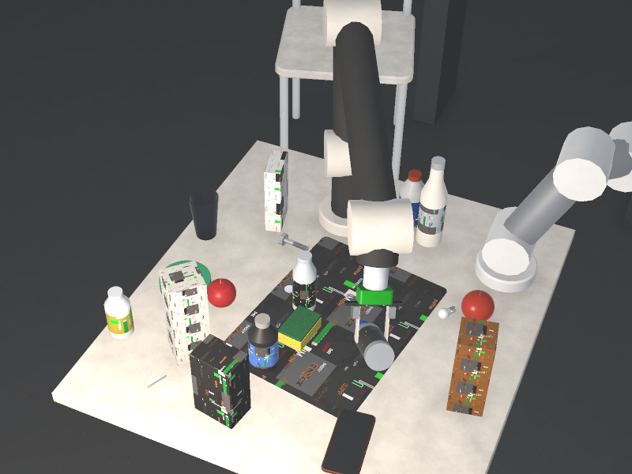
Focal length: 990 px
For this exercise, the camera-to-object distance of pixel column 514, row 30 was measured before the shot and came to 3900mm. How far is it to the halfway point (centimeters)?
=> 195 cm.
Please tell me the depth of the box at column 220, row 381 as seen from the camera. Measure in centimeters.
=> 168 cm.
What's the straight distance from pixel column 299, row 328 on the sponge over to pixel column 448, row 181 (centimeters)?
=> 142 cm.
